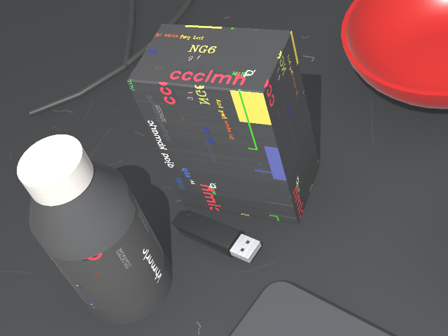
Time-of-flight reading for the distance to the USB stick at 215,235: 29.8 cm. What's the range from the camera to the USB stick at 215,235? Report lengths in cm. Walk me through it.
Depth = 29.8 cm (as stated)
Answer: 29.8 cm
